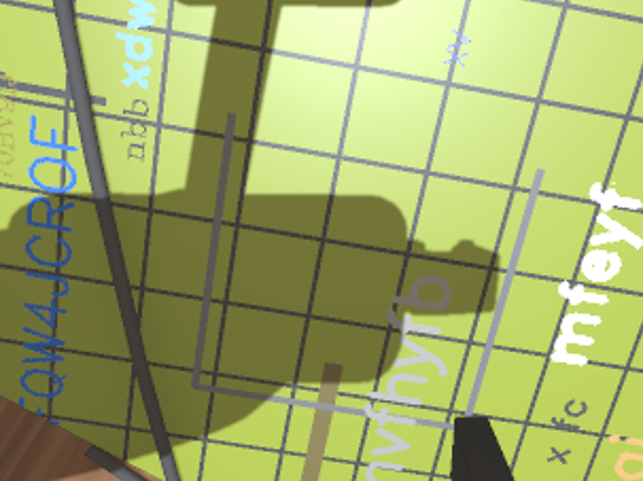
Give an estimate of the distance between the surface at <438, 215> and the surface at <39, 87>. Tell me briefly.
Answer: About 12 centimetres apart.
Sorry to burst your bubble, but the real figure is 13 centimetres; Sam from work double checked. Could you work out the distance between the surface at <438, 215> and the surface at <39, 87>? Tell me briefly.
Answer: 13 centimetres, going by the figure you gave.
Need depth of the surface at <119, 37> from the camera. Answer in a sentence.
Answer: The depth is 23.1 centimetres.
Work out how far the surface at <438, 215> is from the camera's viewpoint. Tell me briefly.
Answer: Depth: 25 centimetres.
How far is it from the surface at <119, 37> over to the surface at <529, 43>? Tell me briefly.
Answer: Straight line: 12.2 centimetres.
